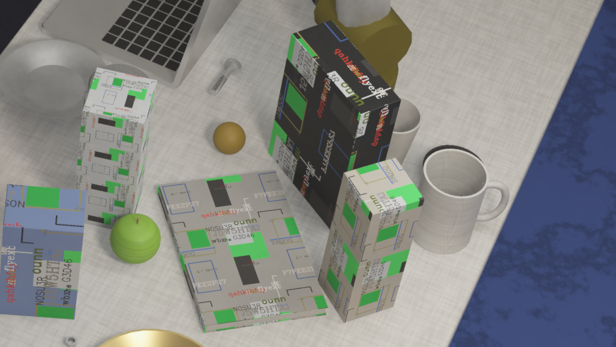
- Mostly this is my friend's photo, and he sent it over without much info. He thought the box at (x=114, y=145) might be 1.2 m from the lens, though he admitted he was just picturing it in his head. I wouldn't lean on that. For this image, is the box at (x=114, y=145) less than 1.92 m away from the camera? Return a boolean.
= false
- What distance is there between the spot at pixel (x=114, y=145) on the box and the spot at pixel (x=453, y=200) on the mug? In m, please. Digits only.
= 0.42
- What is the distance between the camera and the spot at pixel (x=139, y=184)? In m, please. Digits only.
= 2.52
